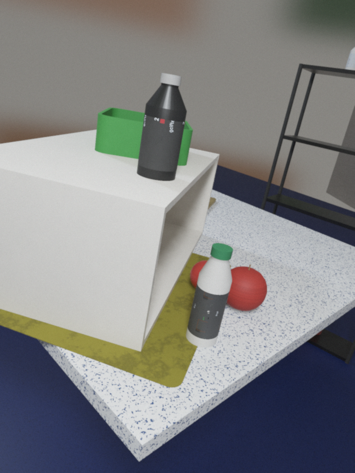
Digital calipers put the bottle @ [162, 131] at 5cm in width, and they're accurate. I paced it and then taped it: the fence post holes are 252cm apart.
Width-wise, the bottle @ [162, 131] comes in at 5cm.
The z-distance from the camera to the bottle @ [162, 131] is 46cm.
